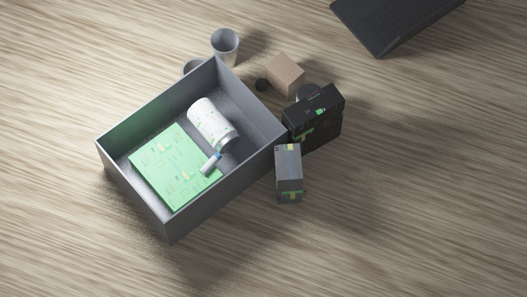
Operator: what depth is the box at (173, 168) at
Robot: About 2.49 metres
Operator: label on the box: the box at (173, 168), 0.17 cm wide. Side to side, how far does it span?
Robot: That 0.17 cm doesn't fit this picture. I'd estimate 0.17 metres.
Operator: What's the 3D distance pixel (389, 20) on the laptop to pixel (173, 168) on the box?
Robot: About 0.78 metres
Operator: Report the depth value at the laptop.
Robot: About 2.74 metres
